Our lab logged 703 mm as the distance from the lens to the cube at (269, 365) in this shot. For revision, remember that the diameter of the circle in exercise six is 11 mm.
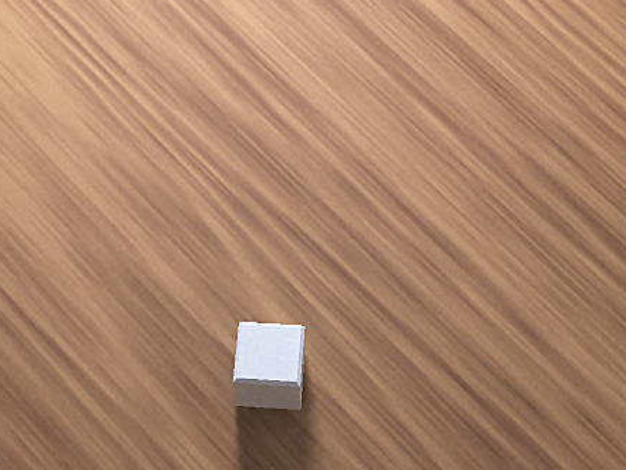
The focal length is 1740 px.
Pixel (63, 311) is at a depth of 745 mm.
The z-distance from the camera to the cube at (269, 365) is 703 mm.
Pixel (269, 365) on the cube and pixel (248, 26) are 187 mm apart.
